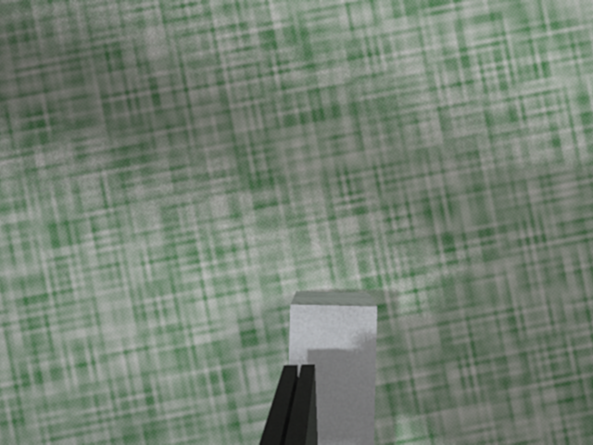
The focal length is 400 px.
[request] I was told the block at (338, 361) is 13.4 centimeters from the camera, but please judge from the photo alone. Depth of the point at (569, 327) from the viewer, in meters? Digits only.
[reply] 0.127
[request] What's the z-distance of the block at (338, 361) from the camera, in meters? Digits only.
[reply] 0.11
